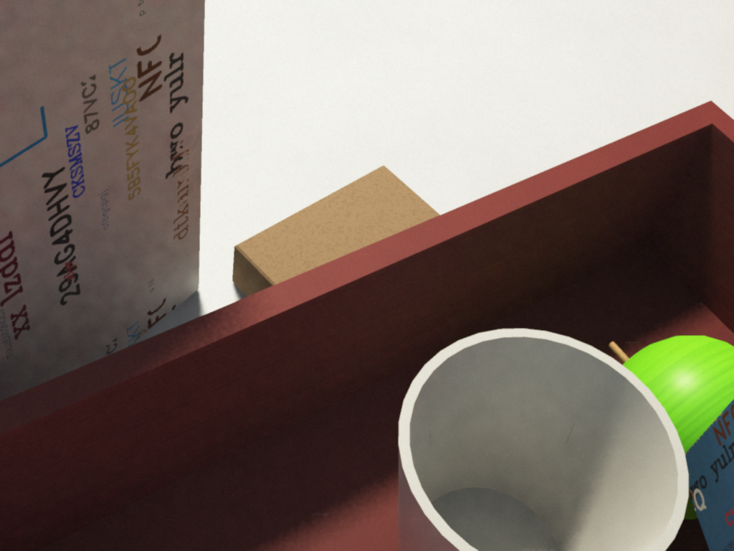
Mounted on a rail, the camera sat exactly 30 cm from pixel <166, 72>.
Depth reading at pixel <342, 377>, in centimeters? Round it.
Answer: ~36 cm.
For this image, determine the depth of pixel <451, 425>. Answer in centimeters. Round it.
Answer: ~32 cm.
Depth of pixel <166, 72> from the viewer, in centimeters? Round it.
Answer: 30 cm.
